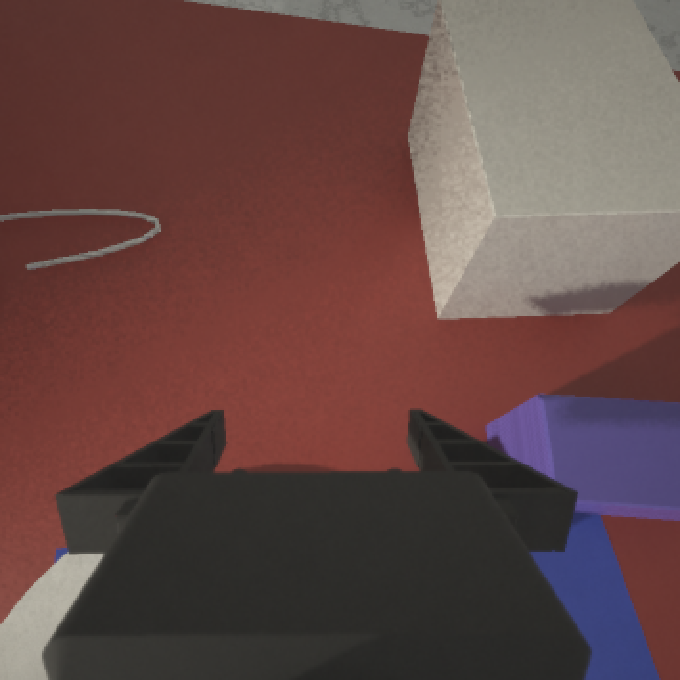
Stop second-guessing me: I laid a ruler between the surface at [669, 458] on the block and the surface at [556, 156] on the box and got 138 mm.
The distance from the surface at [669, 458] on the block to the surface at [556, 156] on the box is 138 mm.
